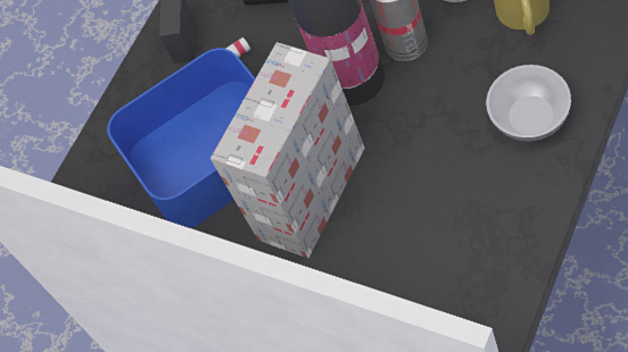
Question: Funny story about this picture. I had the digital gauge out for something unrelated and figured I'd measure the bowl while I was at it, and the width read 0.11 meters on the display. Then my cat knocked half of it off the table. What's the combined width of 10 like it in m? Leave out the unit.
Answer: 1.1

